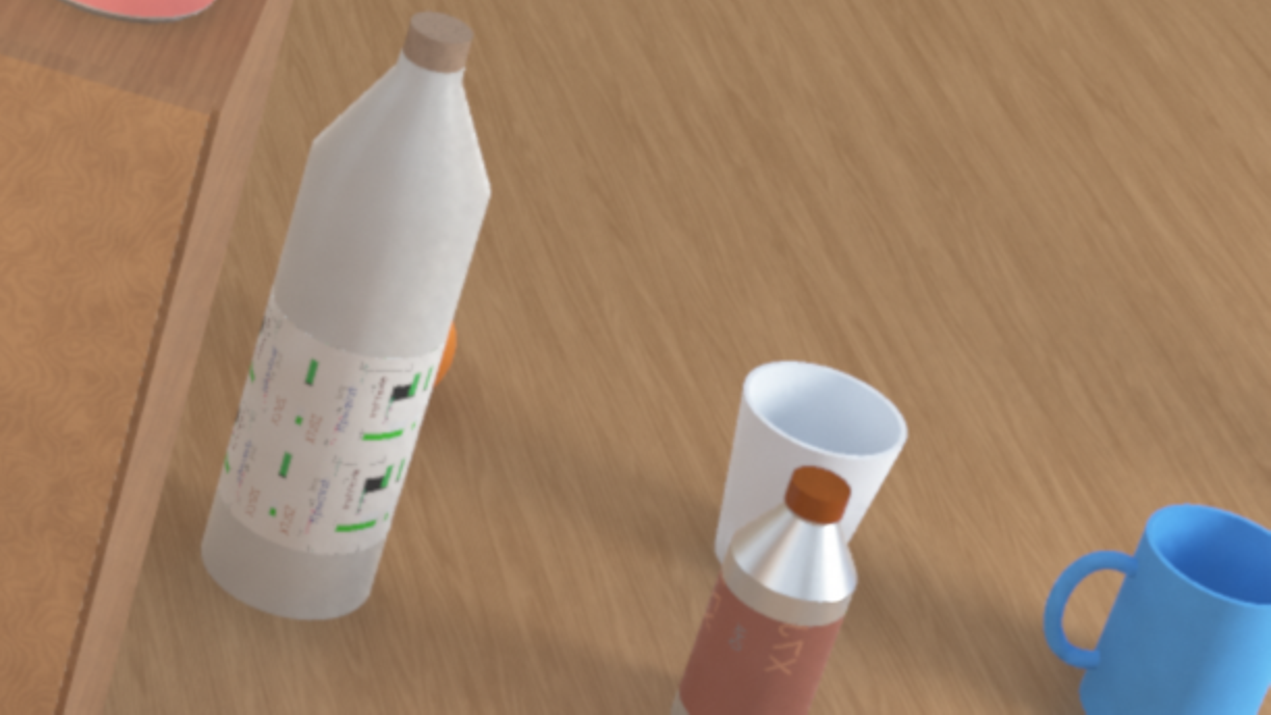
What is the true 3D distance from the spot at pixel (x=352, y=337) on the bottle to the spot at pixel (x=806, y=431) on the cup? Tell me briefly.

Roughly 0.34 meters.

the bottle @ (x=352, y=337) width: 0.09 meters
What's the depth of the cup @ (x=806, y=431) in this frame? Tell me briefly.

It's 2.09 meters away.

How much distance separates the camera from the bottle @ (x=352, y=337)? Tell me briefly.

The camera is 1.84 meters from the bottle @ (x=352, y=337).

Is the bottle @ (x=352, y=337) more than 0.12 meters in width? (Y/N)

N.

